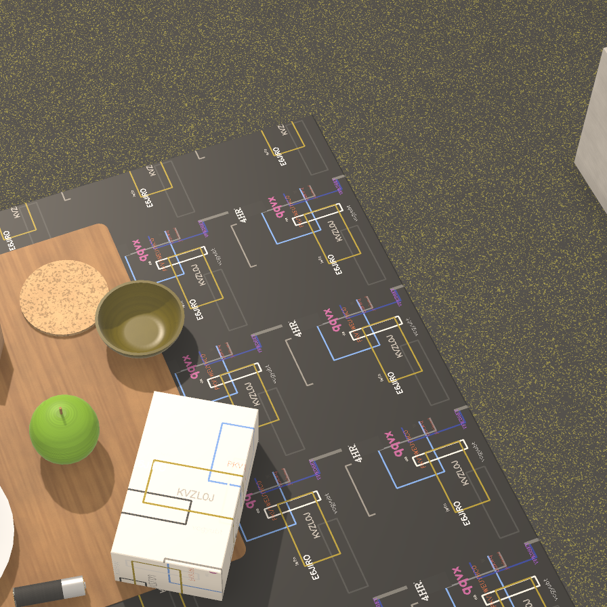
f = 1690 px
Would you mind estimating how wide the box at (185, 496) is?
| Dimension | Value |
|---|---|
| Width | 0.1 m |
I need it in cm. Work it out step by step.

Real span ≈ 10.0 cm (as stated)
So the width is 10.0 cm.
